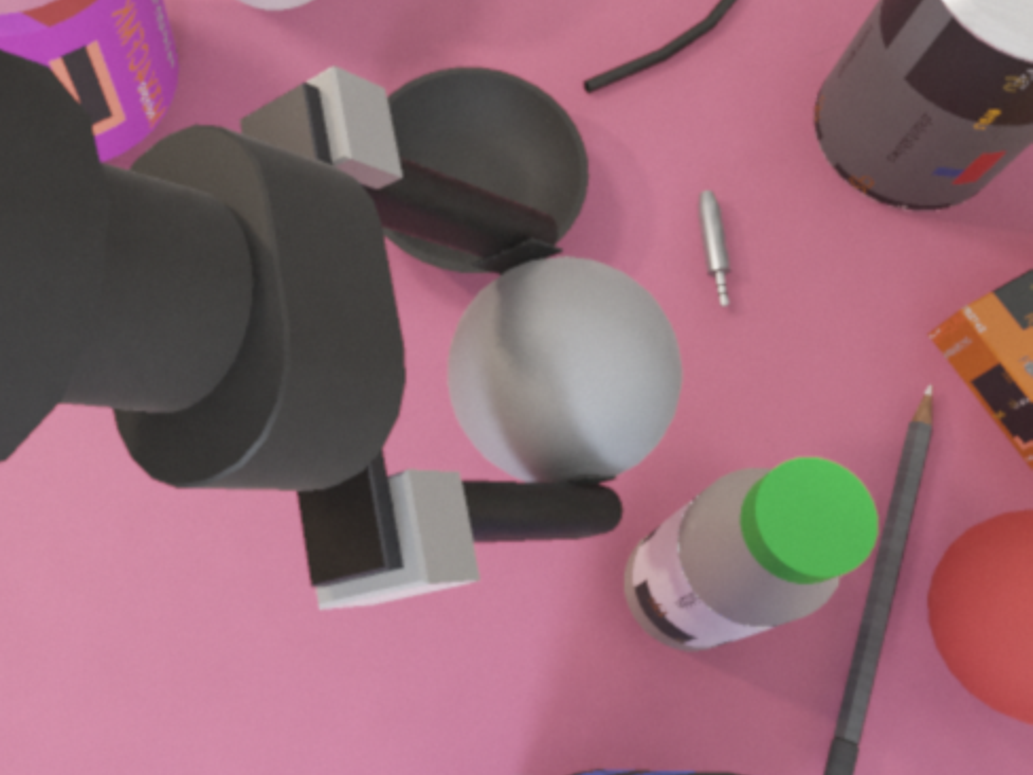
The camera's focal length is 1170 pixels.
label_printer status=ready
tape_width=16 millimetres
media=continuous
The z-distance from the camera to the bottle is 303 millimetres.
